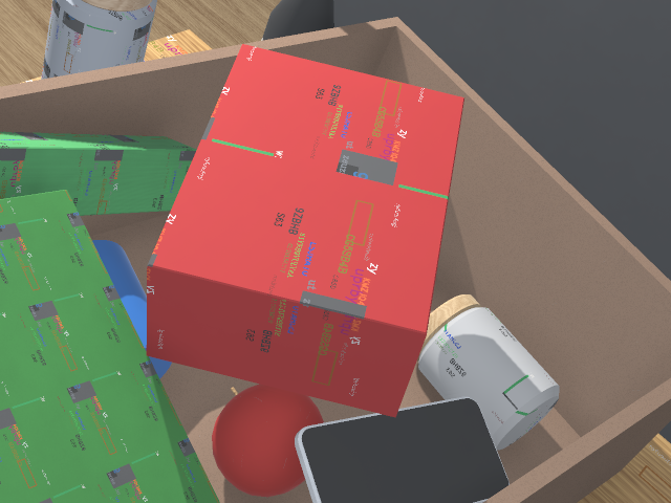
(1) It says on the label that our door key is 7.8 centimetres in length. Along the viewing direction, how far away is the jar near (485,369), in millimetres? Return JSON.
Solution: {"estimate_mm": 748}
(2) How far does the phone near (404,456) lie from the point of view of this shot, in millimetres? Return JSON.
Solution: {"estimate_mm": 665}
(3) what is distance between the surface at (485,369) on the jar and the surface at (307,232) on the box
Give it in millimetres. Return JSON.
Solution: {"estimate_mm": 242}
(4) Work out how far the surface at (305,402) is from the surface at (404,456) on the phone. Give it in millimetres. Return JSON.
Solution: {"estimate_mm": 77}
